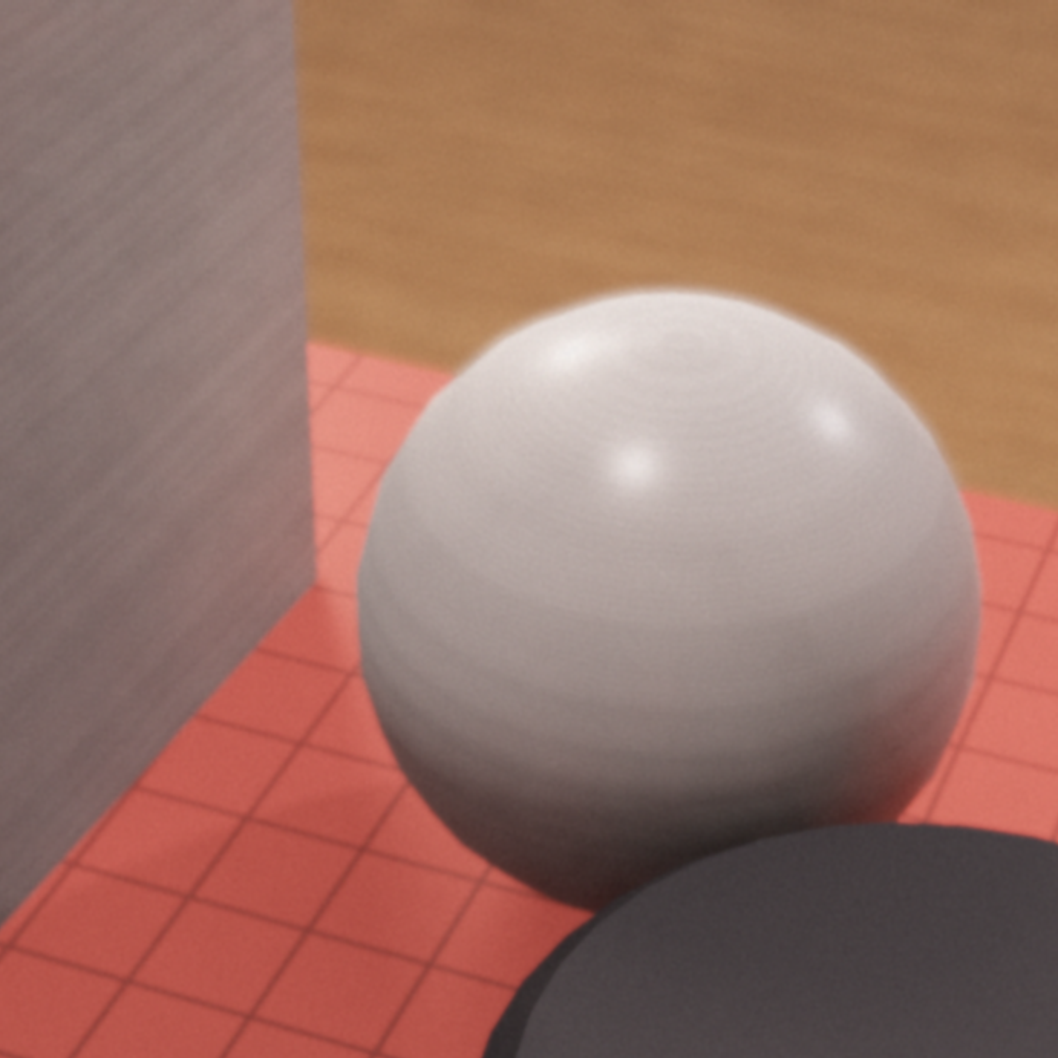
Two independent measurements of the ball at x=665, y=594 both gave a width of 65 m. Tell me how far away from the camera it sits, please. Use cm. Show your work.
65 m can't be right, so I'll go by the picture.
Real span ≈ 6.5 cm
Endpoints: (362, 679), (960, 495)
Span in the image = √((960 - 362)² + (679 - 495)²) = 626 px
Focal length ≈ 2980 px
Depth = focal length × real span / span in the image = 2980 × 6.5 / 626 = 30.9 cm
